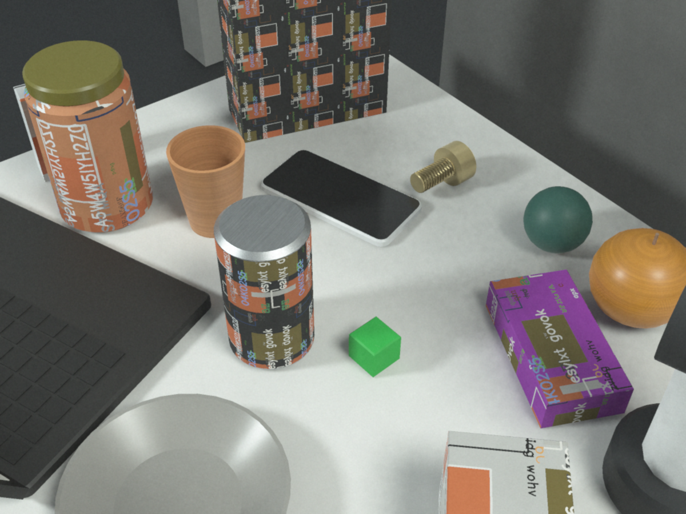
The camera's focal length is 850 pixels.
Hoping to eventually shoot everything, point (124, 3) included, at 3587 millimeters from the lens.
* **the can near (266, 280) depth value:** 571 millimeters.
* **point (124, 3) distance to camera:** 2723 millimeters.
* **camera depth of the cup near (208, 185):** 694 millimeters.
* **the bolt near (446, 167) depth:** 776 millimeters.
